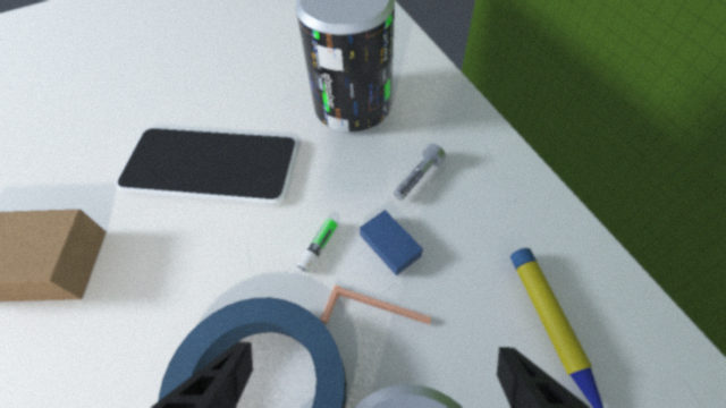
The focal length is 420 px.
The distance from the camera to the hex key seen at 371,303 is 29cm.
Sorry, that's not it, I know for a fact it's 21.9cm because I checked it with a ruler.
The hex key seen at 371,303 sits 21.9cm from the camera.
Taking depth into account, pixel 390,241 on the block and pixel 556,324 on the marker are 9.1cm apart.
